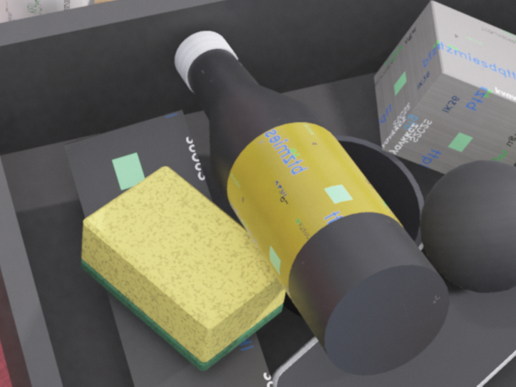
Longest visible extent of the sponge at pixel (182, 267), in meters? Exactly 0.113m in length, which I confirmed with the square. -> 0.113m
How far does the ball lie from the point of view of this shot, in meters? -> approximately 1.03m
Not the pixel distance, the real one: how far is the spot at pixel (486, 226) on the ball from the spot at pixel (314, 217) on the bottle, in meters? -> approximately 0.134m
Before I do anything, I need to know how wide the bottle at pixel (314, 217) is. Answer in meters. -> approximately 0.071m
